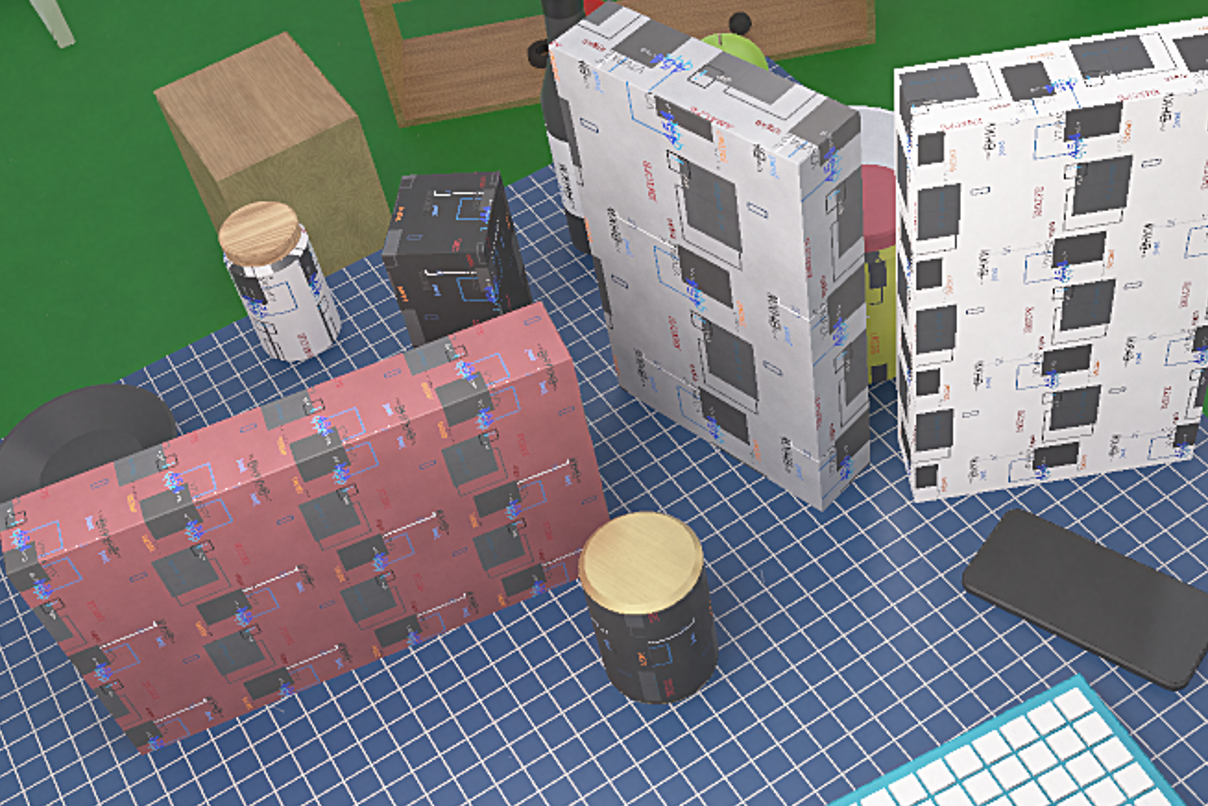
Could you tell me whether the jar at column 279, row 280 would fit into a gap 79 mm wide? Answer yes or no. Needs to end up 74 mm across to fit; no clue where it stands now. yes
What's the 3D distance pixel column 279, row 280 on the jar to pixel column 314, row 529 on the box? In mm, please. 292 mm
